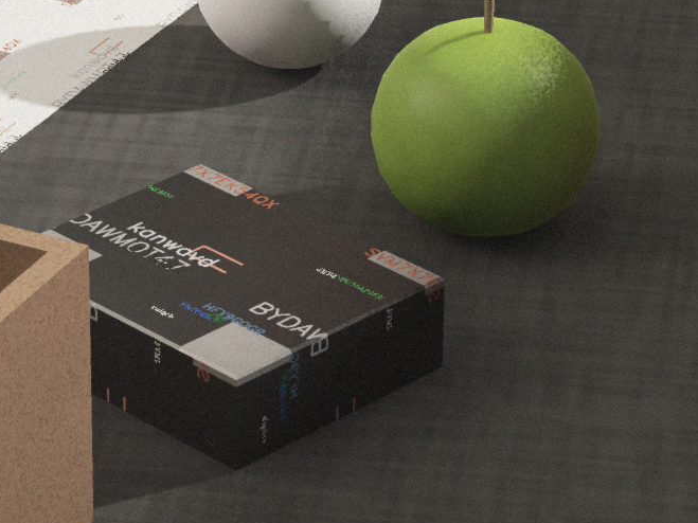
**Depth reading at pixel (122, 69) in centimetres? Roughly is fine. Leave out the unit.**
120

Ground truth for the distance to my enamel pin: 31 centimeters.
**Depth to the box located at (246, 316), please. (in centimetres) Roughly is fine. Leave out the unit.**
101

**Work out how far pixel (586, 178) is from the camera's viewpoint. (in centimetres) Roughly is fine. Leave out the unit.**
110

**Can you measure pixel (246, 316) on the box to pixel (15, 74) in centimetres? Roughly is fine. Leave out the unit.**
21

